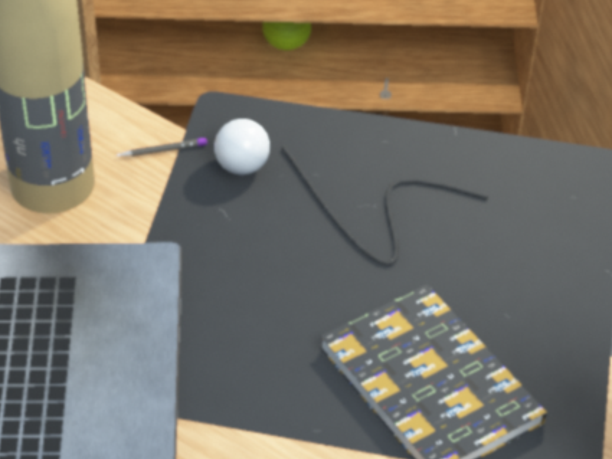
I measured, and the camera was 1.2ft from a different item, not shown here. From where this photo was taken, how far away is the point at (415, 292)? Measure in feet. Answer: 4.8ft
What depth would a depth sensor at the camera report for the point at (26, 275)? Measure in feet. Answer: 4.8ft
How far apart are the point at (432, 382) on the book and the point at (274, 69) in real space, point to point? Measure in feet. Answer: 4.3ft
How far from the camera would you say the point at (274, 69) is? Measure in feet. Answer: 8.6ft
